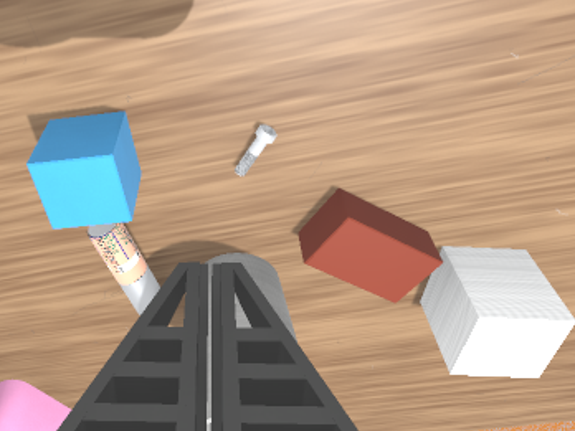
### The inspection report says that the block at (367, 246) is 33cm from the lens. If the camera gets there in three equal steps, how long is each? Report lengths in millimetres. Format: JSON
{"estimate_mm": 110}

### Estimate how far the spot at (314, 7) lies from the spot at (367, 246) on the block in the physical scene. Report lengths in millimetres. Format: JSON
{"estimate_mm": 149}

